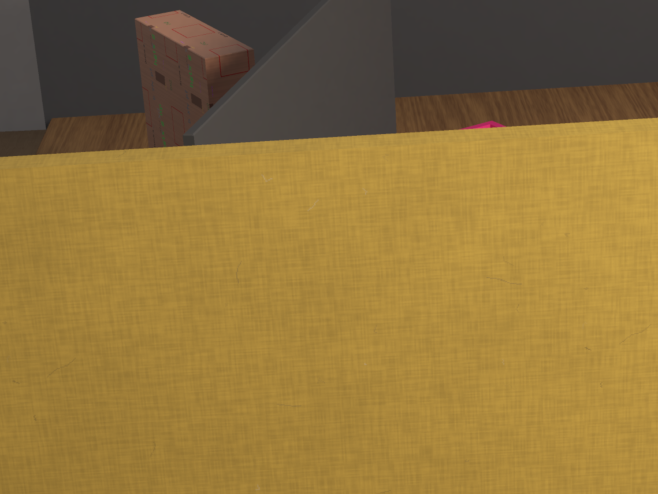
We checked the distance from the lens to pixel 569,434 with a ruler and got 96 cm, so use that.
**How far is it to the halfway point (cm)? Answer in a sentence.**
That would be 48 cm.

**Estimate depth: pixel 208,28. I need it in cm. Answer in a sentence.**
Relative to the camera, pixel 208,28 sits at a depth of 184.4 cm.

